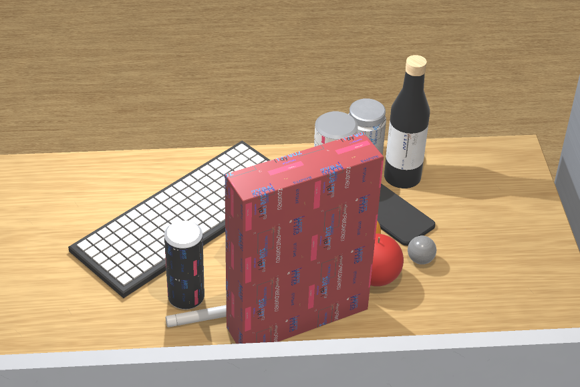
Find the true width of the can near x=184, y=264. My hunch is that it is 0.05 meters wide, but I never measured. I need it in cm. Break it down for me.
Distance from the camera: about 168.2 cm
Edges: (166, 265), (203, 264)
Size in the image = sqrt((203 - 166)^2 + (265 - 264)^2) = 37 px
Focal length: about 1210 px
Actual size = distance from the camera * size in the image / focal length = 168.2 * 37 / 1210 = 5.1 cm
